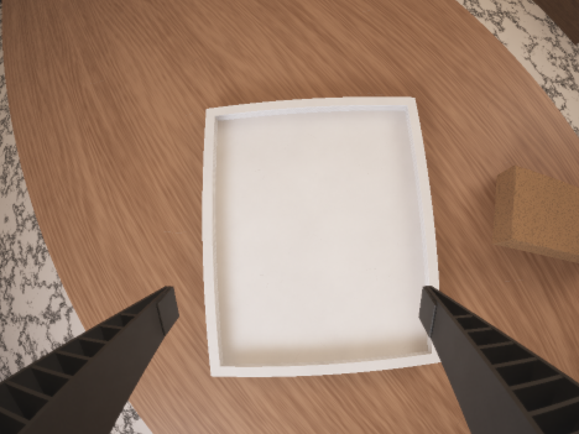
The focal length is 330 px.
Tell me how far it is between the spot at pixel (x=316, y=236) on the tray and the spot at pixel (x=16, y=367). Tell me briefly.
Just about 169.2 centimeters.
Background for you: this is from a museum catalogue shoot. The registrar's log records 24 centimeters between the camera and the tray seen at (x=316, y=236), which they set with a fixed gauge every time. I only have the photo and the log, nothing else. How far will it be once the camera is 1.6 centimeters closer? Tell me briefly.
That comes to 22.4 centimeters.
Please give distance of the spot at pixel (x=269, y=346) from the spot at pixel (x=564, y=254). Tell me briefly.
I get 25 centimeters.
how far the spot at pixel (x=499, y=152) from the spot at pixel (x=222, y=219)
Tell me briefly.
Straight line: 24.2 centimeters.
